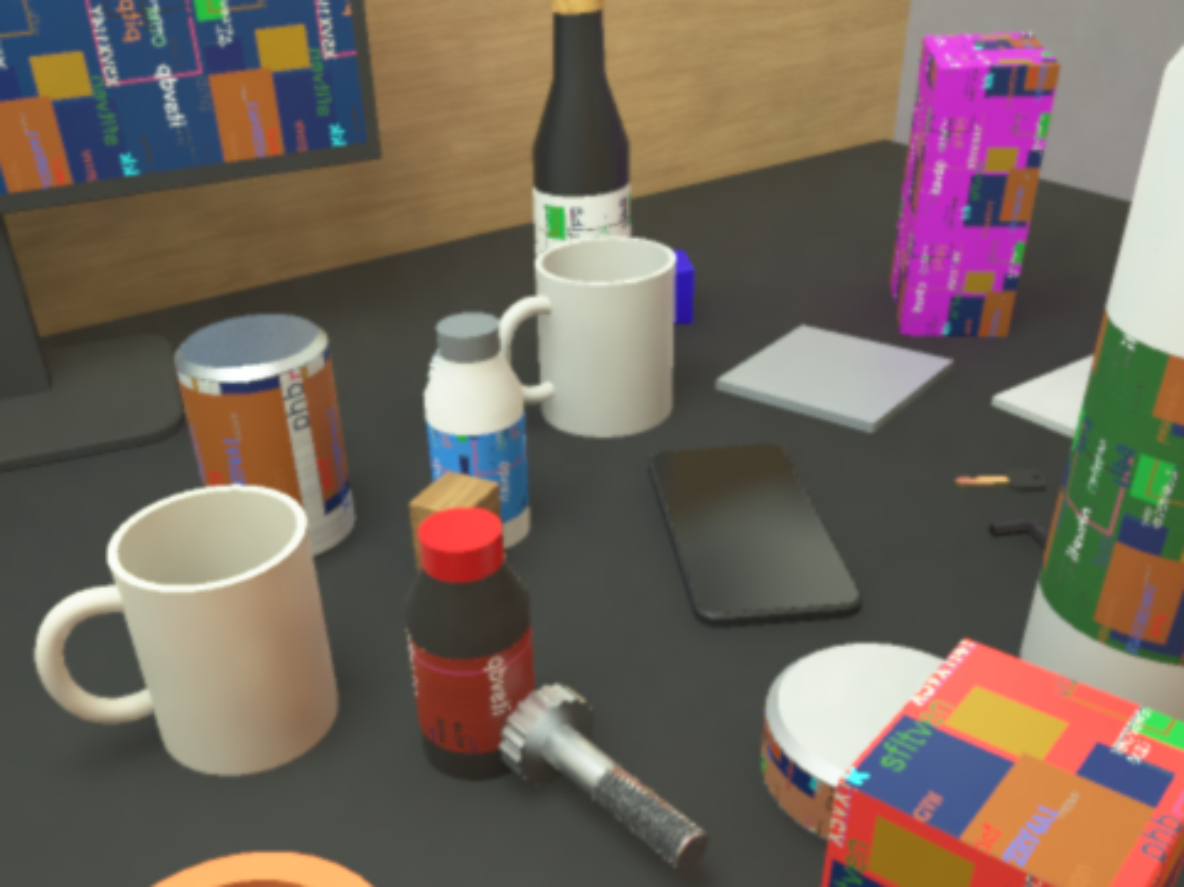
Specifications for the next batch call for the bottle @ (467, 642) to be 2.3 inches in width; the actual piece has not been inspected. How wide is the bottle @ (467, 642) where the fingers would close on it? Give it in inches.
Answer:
1.8
